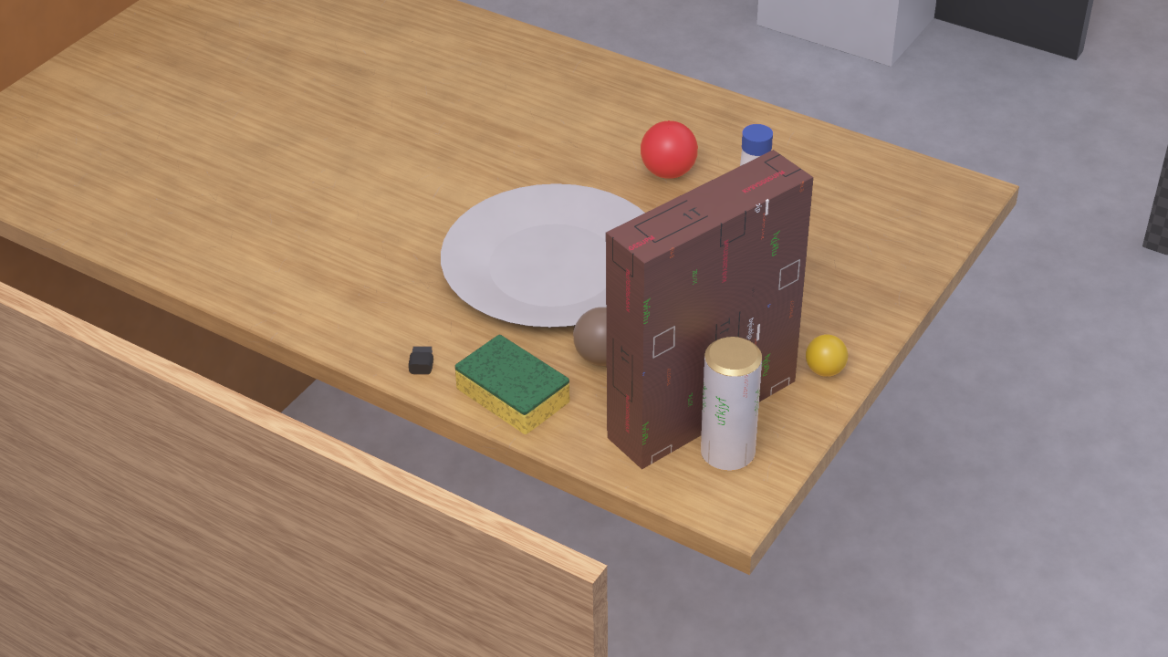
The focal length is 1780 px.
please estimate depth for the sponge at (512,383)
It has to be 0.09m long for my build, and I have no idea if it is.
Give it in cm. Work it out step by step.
Actual size ~ 10.6 cm
Edges: (470, 355), (555, 412)
Size in the image = sqrt((555 - 470)**2 + (412 - 355)**2) = 102 px
Depth = focal length * actual size / size in the image = 1780 * 10.6 / 102 = 185.0 cm
